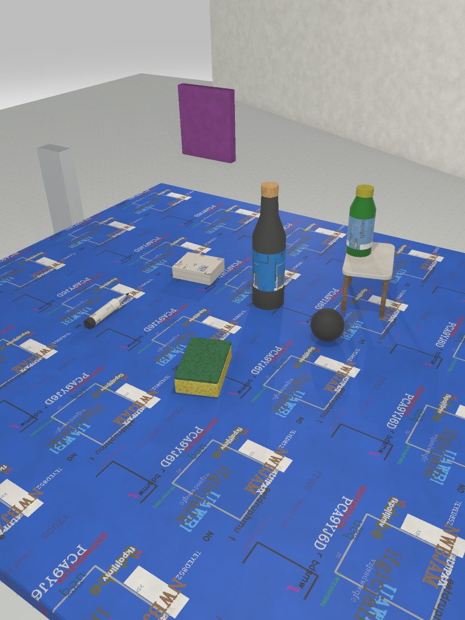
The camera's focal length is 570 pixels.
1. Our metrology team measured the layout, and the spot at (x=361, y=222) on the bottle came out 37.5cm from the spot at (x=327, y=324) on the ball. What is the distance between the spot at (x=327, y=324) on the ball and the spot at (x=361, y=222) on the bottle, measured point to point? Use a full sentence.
Between the spot at (x=327, y=324) on the ball and the spot at (x=361, y=222) on the bottle, the distance is 37.5cm.
